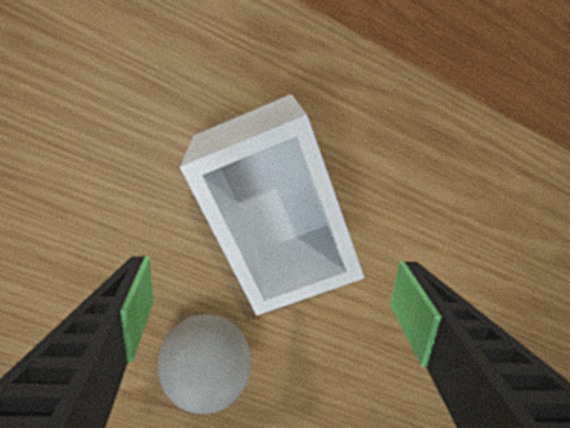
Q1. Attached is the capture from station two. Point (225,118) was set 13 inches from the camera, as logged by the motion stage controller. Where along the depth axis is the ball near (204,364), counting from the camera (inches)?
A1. 13.5 inches

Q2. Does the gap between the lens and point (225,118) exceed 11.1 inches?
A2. Yes

